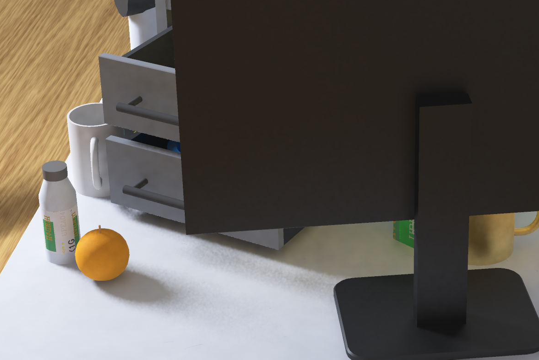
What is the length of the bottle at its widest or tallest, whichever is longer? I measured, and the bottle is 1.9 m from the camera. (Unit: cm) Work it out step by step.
Depth = 190.0 cm (from the question)
Edge pixels: (53, 160), (64, 264)
Span in the image = sqrt((64 - 53)^2 + (264 - 160)^2) = 105 px
Focal length: about 1600 px
Physical span = depth * span in the image / focal length = 190.0 * 105 / 1600 = 12.5 cm
